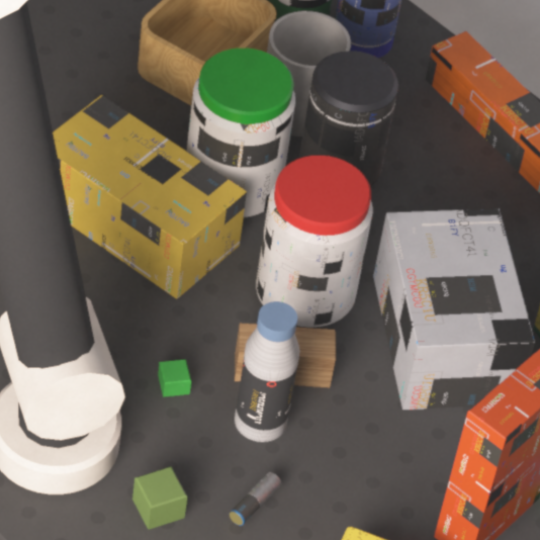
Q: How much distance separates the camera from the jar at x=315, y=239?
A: It's roughly 196 centimetres from the lens.
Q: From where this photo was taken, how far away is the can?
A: That's 207 centimetres.
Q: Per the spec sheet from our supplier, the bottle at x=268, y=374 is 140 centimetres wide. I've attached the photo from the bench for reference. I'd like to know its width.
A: That 140 centimetres doesn't fit this picture. I'd estimate 4 centimetres.
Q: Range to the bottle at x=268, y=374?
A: It's about 190 centimetres away.
